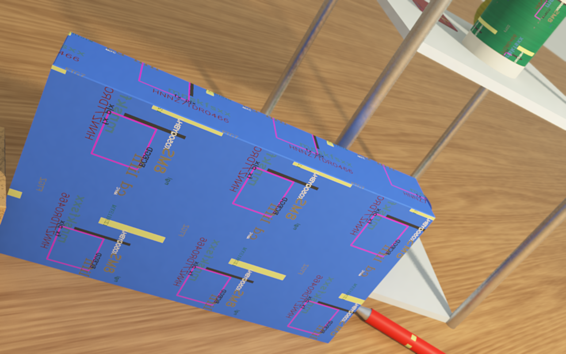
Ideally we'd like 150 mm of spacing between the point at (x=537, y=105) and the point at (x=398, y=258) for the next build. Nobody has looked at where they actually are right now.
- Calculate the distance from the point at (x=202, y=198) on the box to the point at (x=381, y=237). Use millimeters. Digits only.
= 164
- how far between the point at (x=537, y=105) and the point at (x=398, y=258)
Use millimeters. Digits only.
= 202
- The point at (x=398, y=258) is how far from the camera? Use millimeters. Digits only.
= 526
